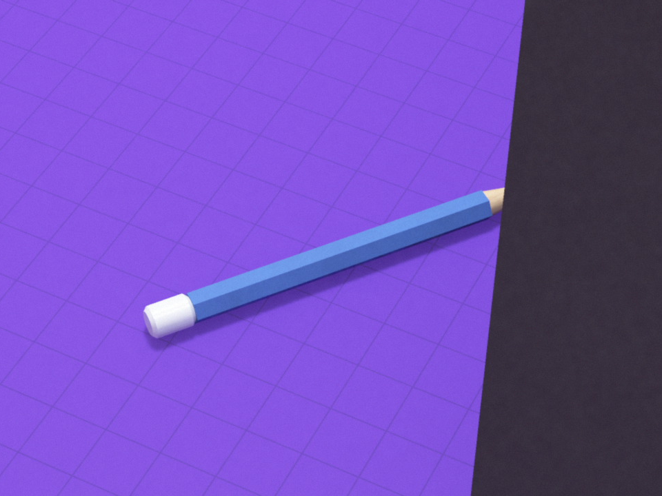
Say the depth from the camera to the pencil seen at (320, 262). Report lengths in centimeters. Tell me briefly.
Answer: About 45.8cm.
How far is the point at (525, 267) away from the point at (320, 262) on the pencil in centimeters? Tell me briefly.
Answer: Close to 14.2cm.
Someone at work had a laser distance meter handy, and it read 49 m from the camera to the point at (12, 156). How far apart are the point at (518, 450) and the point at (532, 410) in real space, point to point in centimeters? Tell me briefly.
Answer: Somewhere around 1.4cm.
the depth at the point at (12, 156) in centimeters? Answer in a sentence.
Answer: About 49.3cm, going by the photo. Is 49 m a typo?
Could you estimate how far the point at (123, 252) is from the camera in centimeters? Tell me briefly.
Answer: Depth: 47cm.
